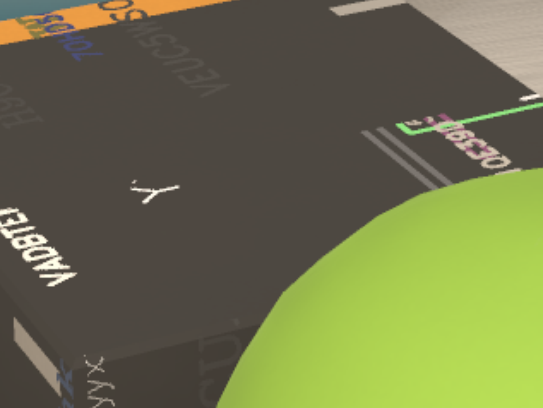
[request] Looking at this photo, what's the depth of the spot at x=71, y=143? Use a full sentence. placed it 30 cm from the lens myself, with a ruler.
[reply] The distance between the lens and the spot at x=71, y=143 is 30 cm.
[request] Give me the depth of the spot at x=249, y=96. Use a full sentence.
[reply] The spot at x=249, y=96 is at a depth of 31.1 cm.
